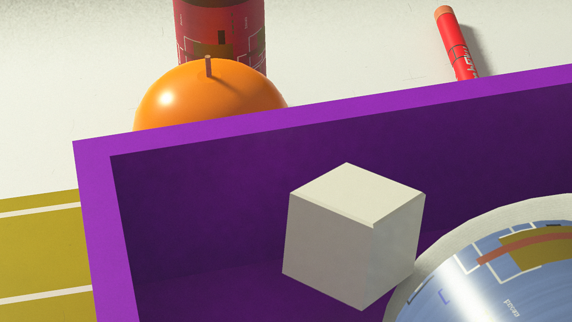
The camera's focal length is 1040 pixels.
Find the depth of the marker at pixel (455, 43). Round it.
0.58 metres
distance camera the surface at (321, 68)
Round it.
0.58 metres
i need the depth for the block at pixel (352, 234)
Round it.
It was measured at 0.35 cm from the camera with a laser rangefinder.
It looks closer to 0.35 metres, so I'd double-check that 0.35 cm.
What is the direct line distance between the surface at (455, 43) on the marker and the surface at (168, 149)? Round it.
0.23 metres
